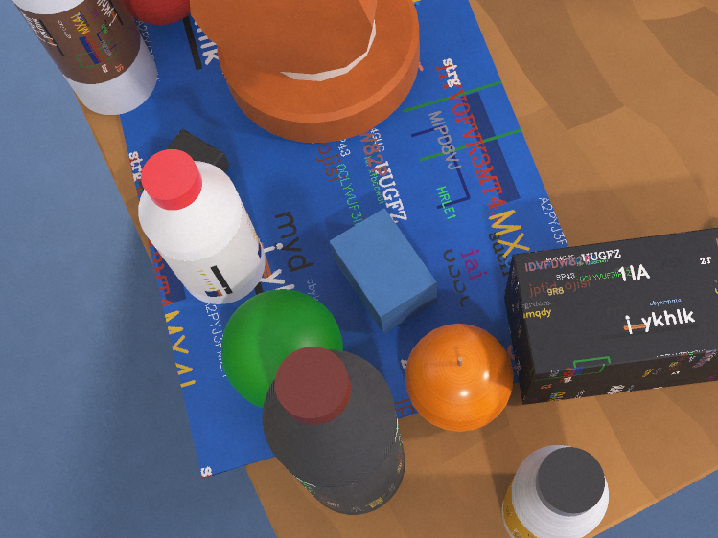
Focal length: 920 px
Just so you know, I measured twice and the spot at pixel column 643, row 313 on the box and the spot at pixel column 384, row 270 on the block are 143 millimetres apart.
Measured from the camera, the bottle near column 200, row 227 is 474 millimetres away.
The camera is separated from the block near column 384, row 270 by 522 millimetres.
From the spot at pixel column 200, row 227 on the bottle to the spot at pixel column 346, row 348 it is 121 millimetres.
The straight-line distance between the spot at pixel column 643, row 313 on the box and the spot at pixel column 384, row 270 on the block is 143 millimetres.
